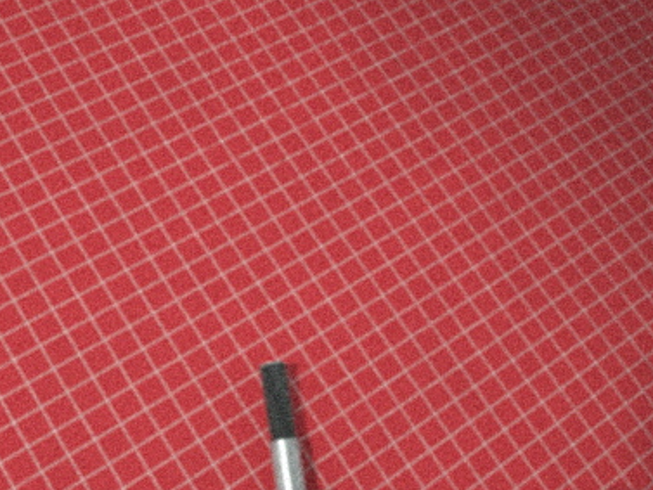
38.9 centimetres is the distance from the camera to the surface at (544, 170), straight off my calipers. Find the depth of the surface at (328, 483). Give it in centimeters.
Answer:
30.6 centimeters
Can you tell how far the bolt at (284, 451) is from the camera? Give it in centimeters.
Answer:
29 centimeters
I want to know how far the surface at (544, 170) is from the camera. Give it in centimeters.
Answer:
38.9 centimeters
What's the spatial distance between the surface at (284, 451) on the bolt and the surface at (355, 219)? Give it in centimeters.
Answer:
13.2 centimeters
